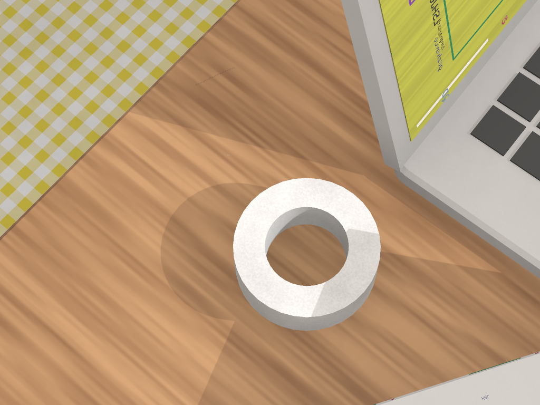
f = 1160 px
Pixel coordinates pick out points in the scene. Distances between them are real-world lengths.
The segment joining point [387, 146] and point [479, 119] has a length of 4.4 centimetres.
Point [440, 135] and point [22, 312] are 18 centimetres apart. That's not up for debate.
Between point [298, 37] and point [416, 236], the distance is 10.3 centimetres.
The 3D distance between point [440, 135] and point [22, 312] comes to 18 centimetres.
